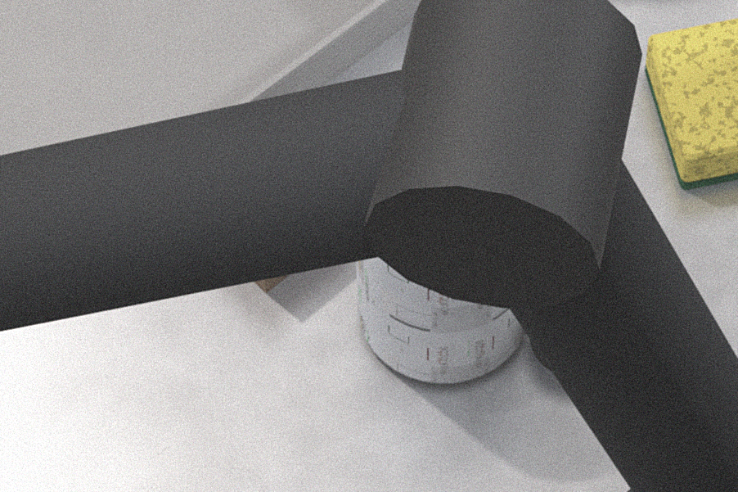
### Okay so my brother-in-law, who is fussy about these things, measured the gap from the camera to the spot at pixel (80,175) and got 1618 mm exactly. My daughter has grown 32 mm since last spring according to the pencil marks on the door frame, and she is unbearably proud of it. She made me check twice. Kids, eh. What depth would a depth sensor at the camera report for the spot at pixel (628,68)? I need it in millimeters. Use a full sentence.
Measured from the camera, the spot at pixel (628,68) is 1591 mm away.

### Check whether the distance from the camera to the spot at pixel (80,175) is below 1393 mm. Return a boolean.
false

